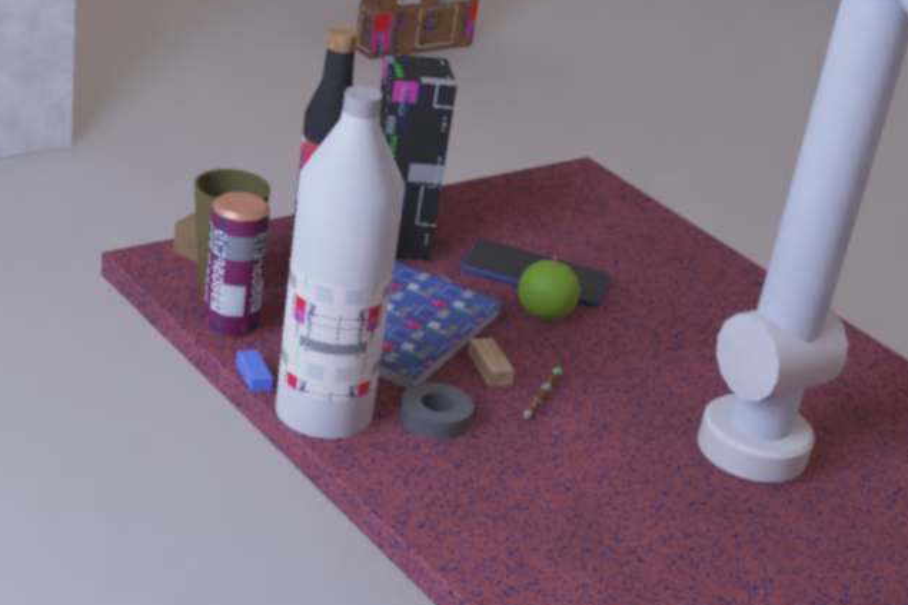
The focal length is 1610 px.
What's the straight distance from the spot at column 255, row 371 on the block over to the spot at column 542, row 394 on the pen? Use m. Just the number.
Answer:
0.27
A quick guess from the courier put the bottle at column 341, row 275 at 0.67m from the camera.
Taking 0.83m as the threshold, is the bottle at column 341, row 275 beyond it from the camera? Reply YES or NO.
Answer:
YES.
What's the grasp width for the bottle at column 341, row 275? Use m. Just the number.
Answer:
0.08
